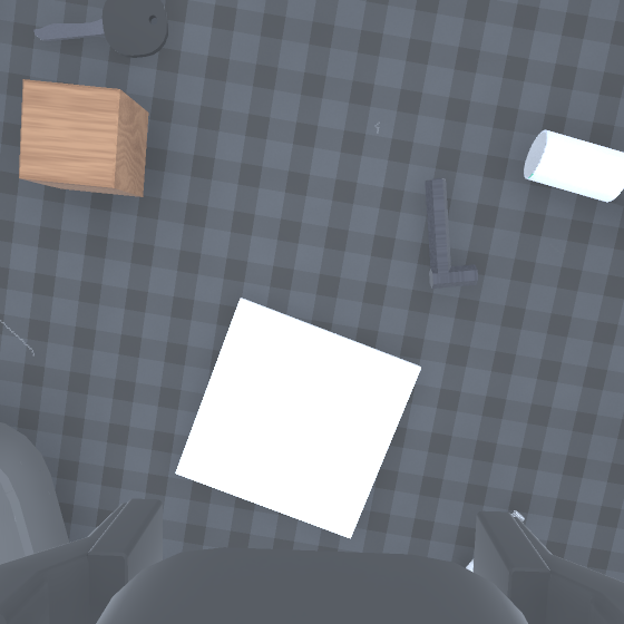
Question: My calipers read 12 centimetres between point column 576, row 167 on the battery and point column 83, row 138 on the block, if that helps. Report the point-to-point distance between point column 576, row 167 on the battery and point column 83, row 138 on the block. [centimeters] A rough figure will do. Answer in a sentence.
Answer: The vector from point column 576, row 167 on the battery to point column 83, row 138 on the block has a length of 12 centimetres.

